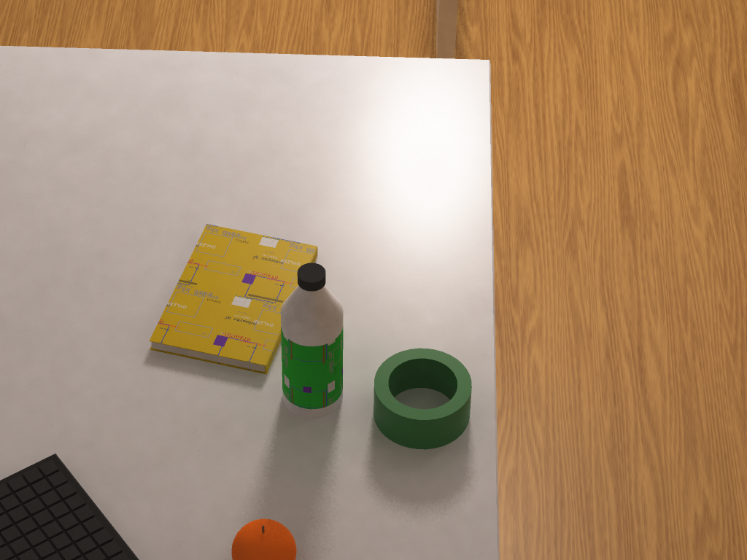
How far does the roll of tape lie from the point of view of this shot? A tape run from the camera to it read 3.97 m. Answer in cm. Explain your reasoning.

Depth: about 397.0 cm (your figure)
No estimate is needed, so the answer is 397.0 cm.
